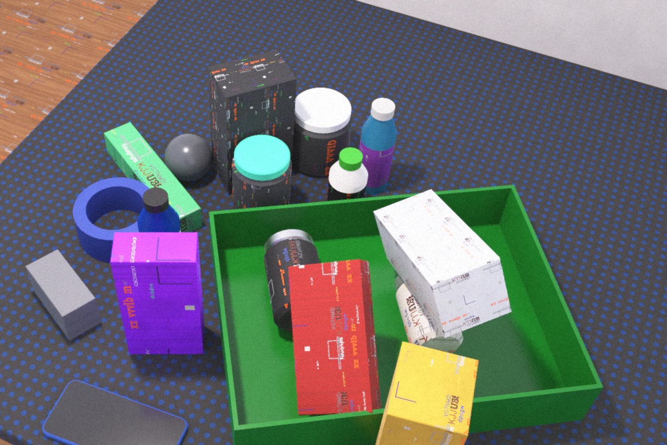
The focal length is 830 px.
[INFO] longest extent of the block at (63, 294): 4in
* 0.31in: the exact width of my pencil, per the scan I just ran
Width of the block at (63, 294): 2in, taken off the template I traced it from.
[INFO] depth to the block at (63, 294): 37in
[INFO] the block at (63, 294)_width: 2in
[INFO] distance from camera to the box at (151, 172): 43in
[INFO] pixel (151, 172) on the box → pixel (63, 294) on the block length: 9in
